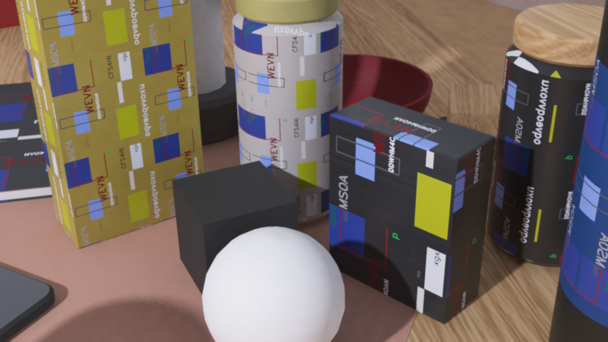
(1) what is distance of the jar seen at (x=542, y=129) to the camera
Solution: 16.1 inches
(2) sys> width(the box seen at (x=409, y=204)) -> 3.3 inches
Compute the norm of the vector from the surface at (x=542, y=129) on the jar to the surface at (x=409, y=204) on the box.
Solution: 3.3 inches
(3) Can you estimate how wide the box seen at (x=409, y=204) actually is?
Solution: 3.3 inches
